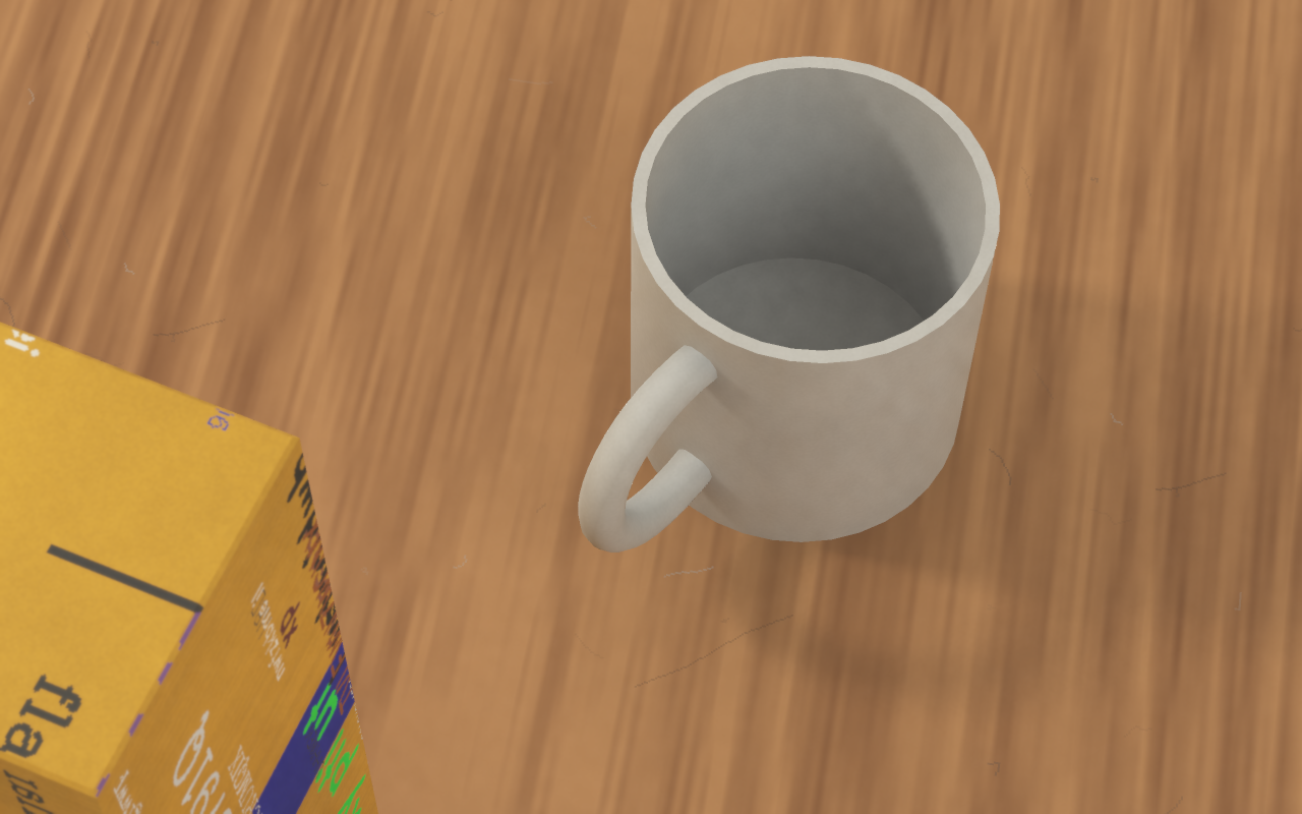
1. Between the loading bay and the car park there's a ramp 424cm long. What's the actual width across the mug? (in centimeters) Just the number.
7.5
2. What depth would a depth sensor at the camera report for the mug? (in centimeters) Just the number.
66.8
